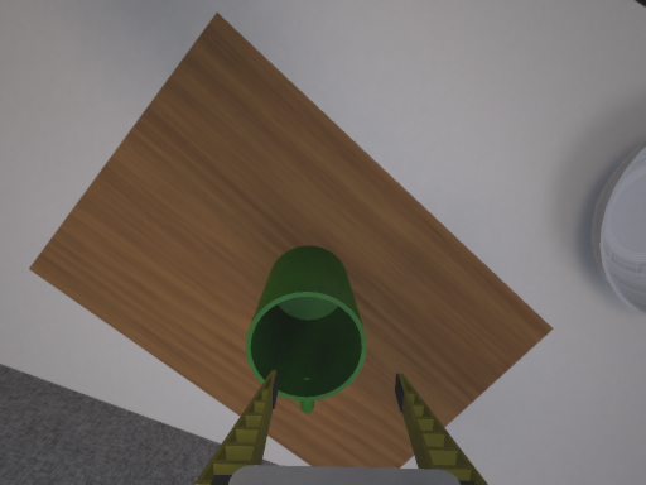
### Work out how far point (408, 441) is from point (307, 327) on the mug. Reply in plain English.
Between point (307, 327) on the mug and point (408, 441), the distance is 0.175 m.

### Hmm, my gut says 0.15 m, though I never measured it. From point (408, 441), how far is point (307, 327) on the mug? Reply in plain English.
The distance from point (307, 327) on the mug to point (408, 441) is 0.175 m.

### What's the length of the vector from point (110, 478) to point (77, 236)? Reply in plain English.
Between point (110, 478) and point (77, 236), the distance is 0.523 m.

